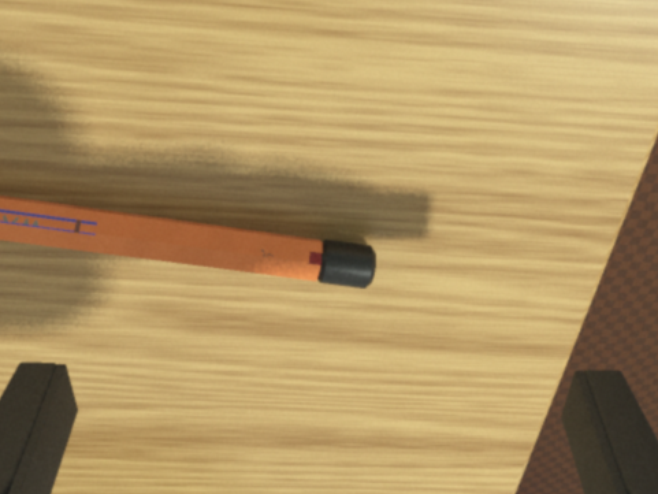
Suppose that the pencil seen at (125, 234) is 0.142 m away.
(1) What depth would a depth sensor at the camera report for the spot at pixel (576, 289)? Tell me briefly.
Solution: 0.166 m.
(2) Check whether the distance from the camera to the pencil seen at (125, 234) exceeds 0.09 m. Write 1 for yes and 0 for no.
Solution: 1
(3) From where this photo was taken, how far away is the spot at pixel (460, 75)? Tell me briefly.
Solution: It's 0.134 m away.
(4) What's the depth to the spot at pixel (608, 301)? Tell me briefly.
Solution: The camera is 1.255 m from the spot at pixel (608, 301).
